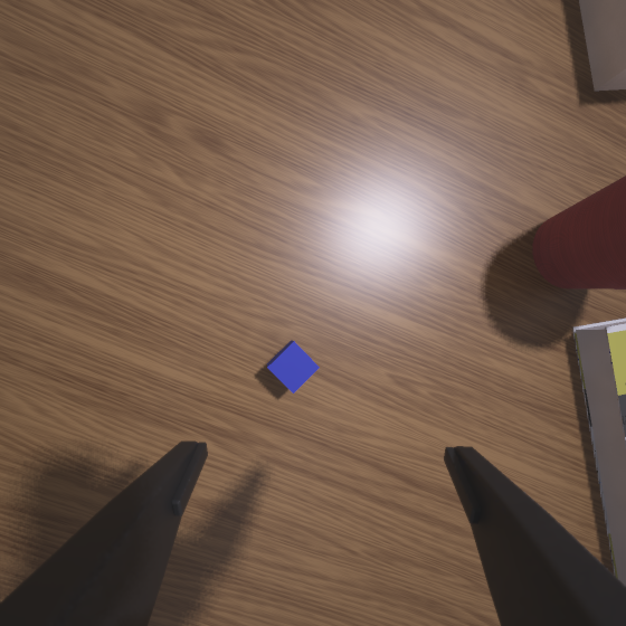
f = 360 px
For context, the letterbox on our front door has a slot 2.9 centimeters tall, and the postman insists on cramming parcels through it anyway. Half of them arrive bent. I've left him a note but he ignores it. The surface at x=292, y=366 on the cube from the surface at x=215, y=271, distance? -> Around 7.5 centimeters, point to point.
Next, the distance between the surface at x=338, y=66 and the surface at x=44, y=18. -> Approximately 17.7 centimeters.
